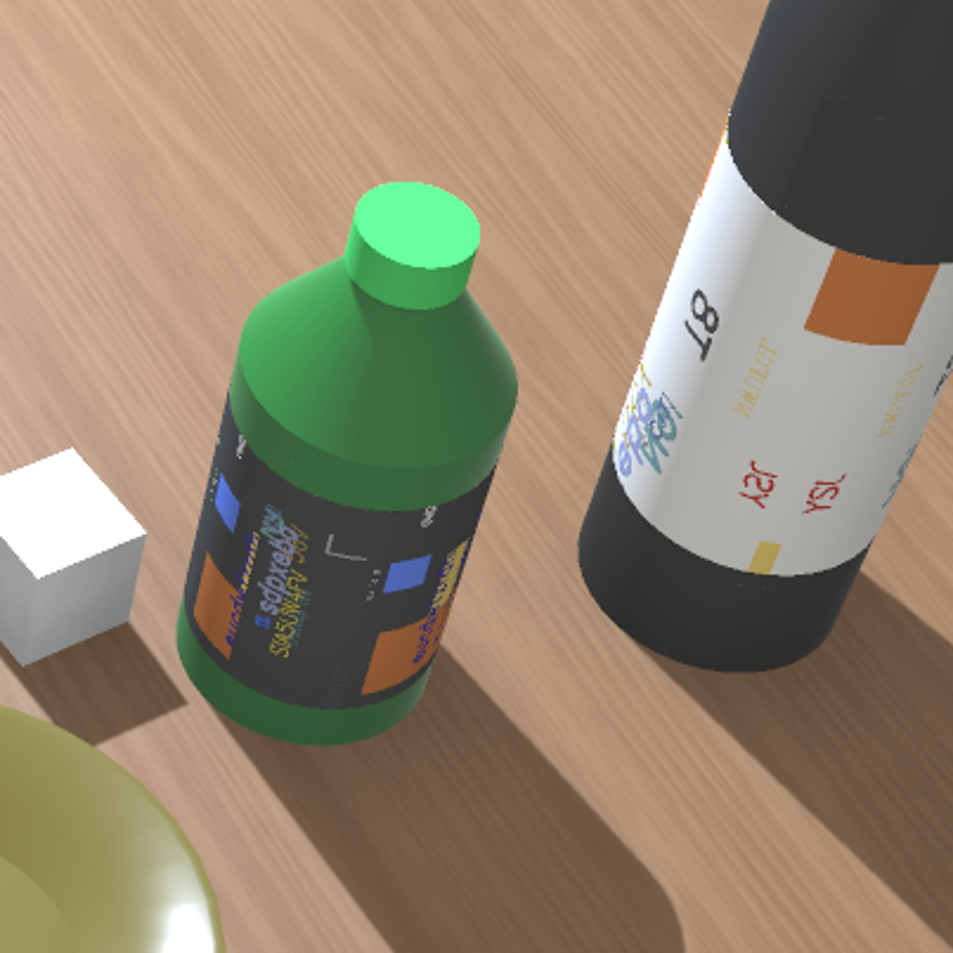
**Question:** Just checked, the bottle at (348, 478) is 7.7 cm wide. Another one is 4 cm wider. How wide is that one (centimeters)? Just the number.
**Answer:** 11.7

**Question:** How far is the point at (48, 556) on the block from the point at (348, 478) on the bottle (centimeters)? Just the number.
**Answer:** 10.9

